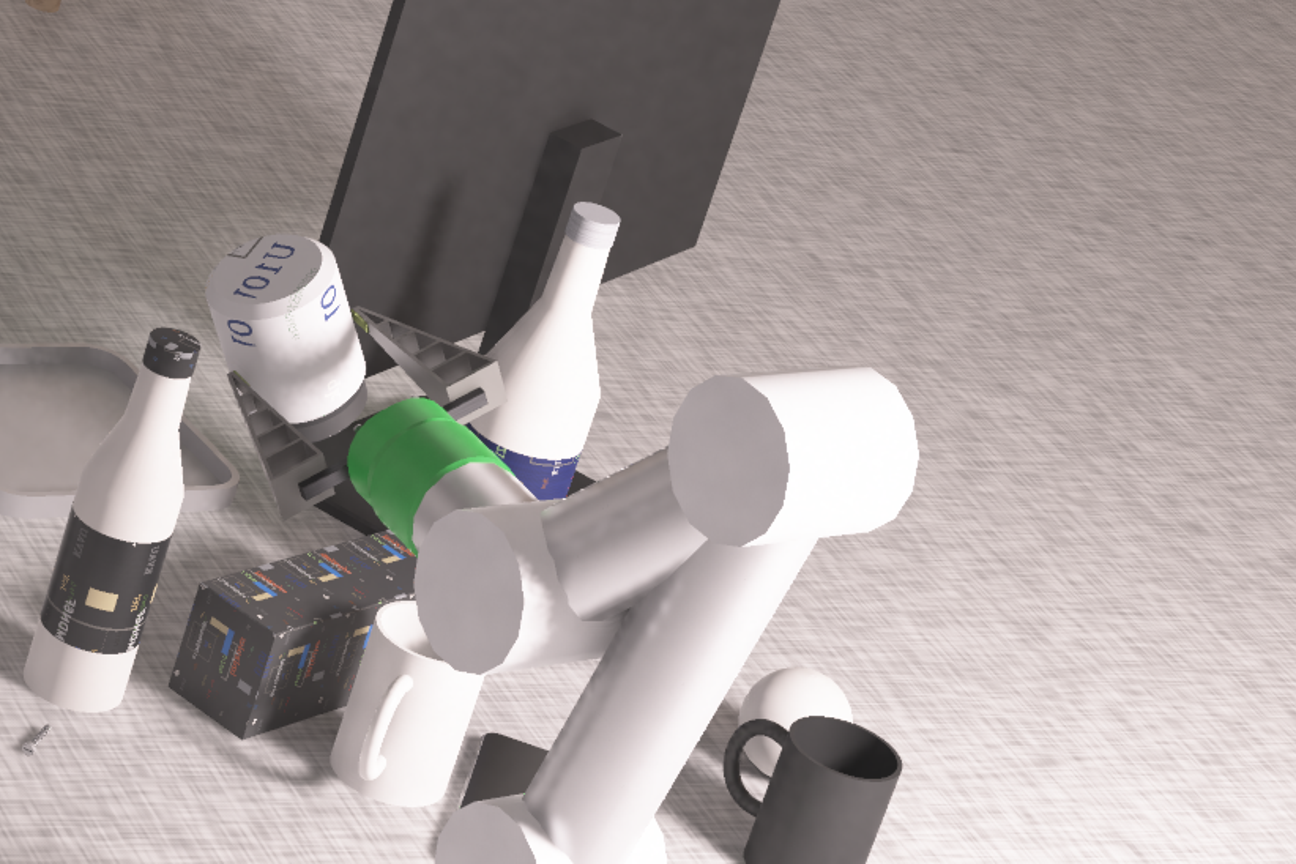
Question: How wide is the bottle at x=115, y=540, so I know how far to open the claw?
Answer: 0.06 m

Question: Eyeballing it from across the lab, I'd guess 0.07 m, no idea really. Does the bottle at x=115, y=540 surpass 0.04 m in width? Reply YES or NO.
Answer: YES

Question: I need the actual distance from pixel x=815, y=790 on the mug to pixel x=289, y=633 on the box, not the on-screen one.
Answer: 0.32 m

